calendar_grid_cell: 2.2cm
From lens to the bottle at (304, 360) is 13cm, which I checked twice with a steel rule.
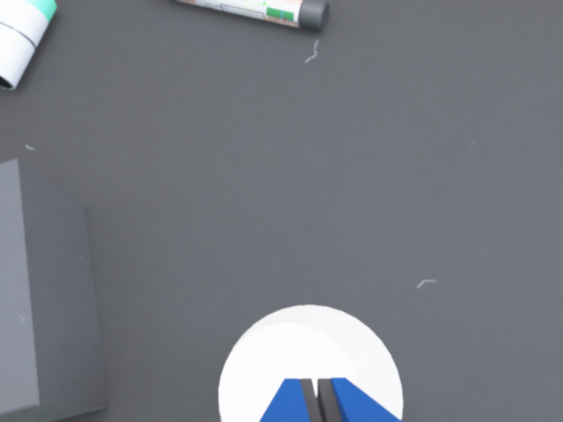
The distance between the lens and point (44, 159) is 29cm.
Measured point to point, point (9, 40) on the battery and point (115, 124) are 6cm apart.
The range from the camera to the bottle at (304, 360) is 13cm.
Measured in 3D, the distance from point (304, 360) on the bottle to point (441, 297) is 12cm.
